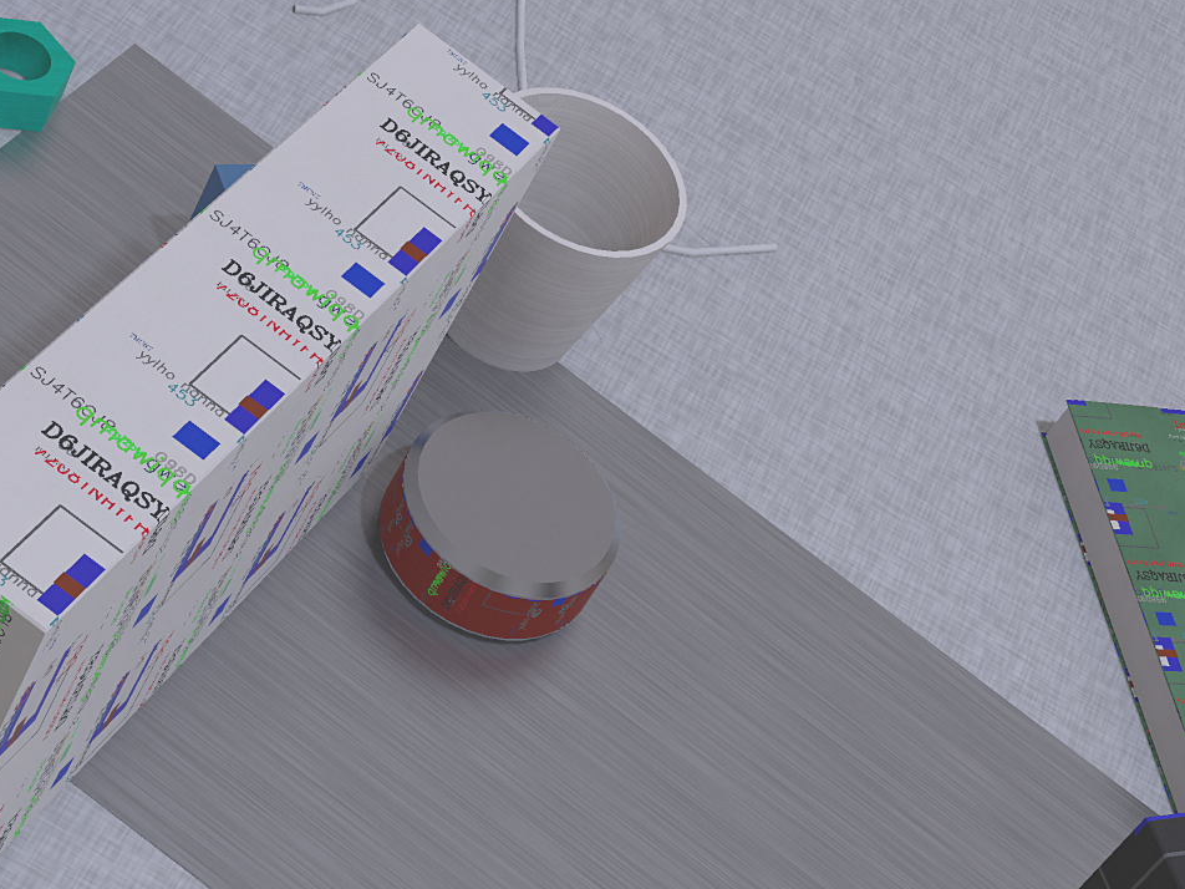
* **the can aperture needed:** 0.08 meters
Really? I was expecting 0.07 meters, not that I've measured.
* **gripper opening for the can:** 0.08 meters
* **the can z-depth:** 1.22 meters
